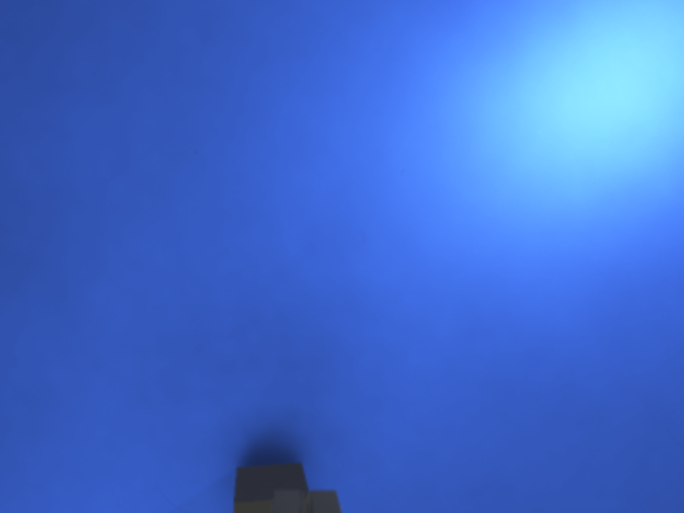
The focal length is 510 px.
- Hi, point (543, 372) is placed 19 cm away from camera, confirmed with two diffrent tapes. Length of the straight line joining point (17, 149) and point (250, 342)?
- 10.2 cm
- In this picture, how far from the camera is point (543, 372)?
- 19 cm
